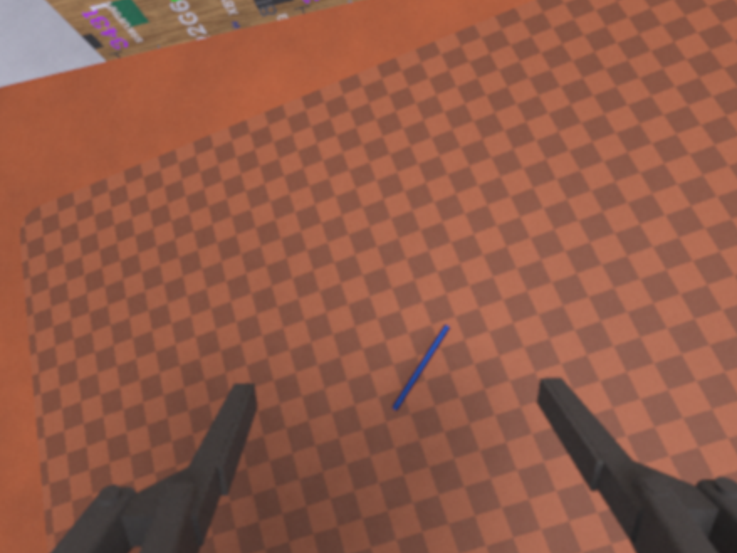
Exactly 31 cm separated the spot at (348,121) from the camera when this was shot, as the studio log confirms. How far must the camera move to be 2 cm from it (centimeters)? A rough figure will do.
29

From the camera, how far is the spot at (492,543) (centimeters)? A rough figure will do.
23

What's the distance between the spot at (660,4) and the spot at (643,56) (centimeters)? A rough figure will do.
4

